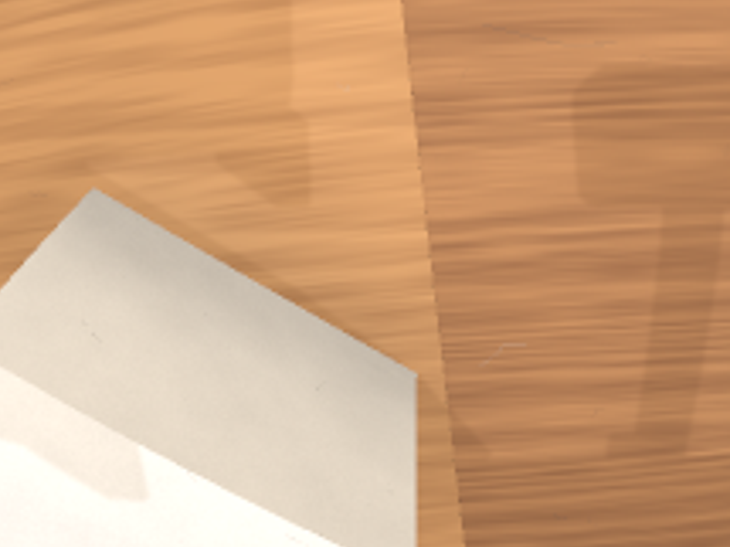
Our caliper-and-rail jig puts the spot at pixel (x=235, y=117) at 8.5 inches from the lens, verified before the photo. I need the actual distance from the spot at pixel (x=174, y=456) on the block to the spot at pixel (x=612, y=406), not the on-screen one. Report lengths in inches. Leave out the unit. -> 5.3
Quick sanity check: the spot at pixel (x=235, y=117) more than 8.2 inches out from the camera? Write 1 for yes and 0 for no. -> 1
